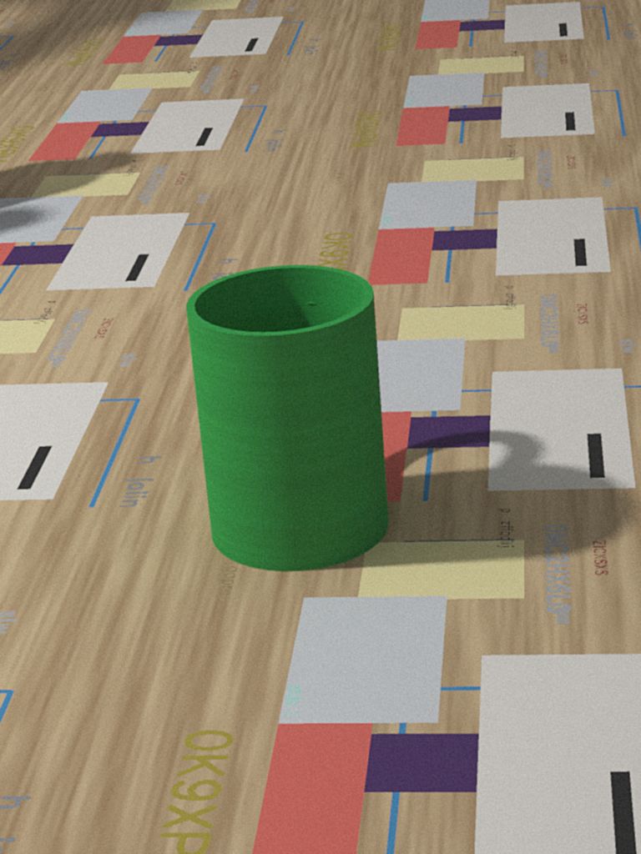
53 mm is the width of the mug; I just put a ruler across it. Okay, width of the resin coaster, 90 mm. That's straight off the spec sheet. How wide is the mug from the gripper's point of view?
53 mm
